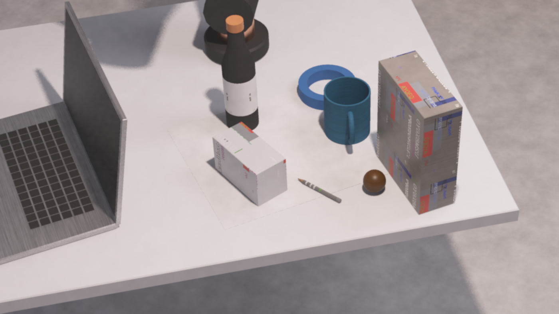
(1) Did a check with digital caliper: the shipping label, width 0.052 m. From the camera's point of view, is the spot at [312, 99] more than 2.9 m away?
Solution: No
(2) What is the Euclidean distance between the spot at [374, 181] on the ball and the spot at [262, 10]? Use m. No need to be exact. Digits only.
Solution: 0.6
